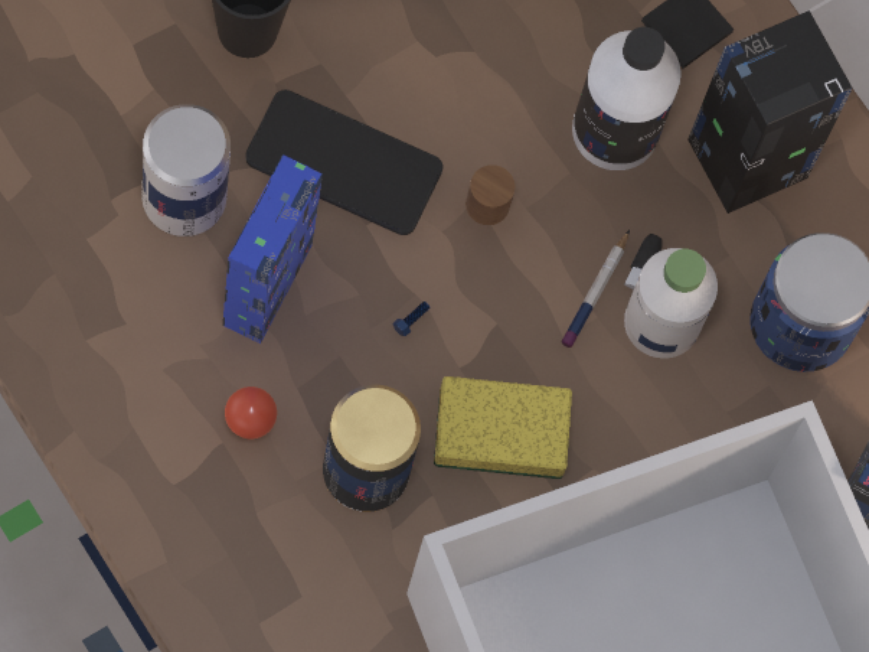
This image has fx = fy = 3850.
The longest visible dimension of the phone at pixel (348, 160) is 14 centimeters.
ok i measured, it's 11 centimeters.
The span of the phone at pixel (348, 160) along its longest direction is 11 centimeters.
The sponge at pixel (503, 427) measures 5 centimeters across.
